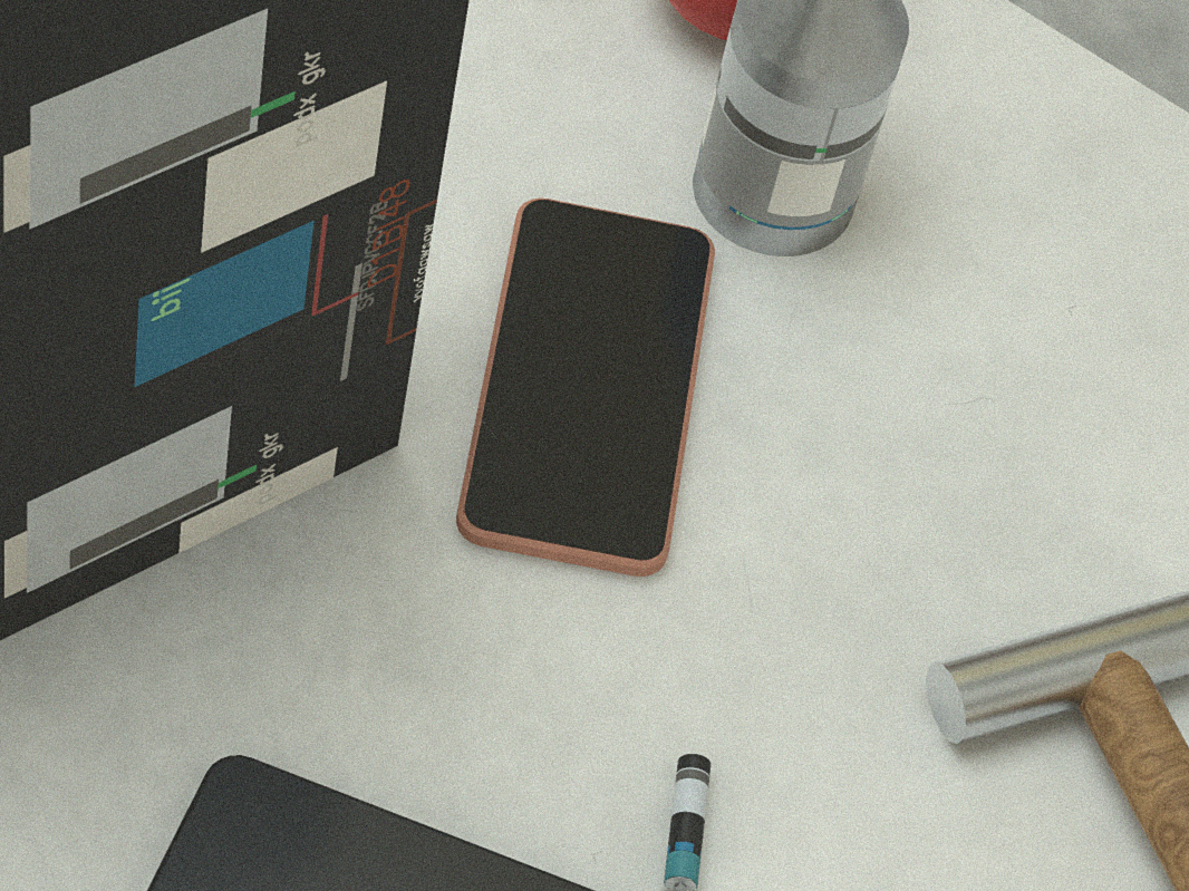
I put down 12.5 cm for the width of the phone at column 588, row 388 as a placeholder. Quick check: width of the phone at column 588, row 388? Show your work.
Distance from the camera ~ 115.2 cm
Opposite edges: (486, 366), (690, 407)
Span in pixels = sqrt((690 - 486)**2 + (407 - 366)**2) = 208 px
Focal length ~ 3450 px
Physical span = distance from the camera * span in pixels / focal length = 115.2 * 208 / 3450 = 6.9 cm
